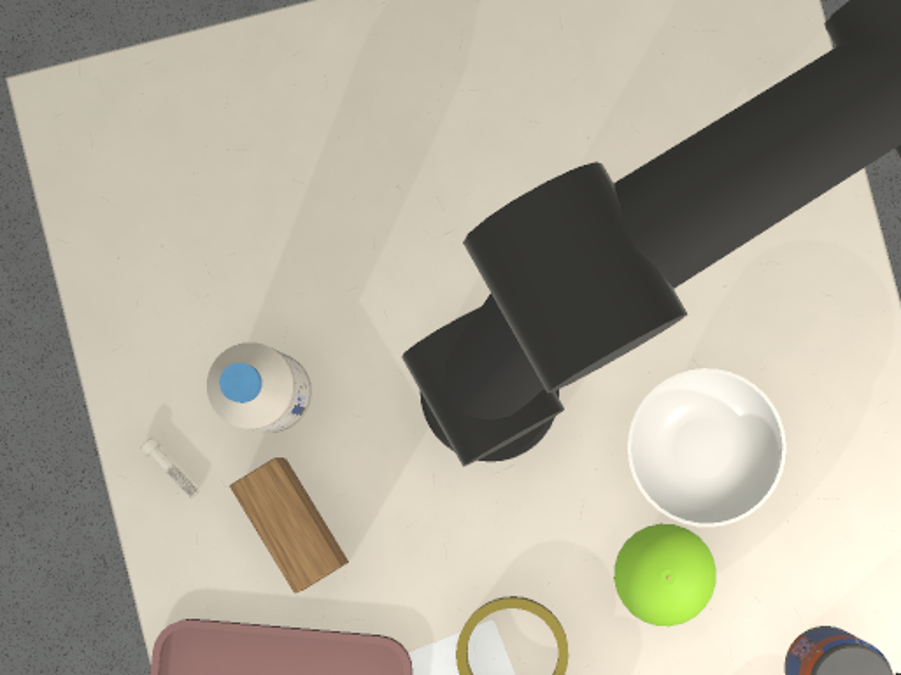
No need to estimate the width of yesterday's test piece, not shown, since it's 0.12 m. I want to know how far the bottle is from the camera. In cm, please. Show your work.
Physical span ≈ 6.4 cm
Opposite edges: (249, 428), (269, 348)
Span in pixels = sqrt((269 - 249)^2 + (428 - 348)^2) = 82 px
Focal length ≈ 1660 px
Depth = focal length * physical span / span in pixels = 1660 * 6.4 / 82 = 129.6 cm
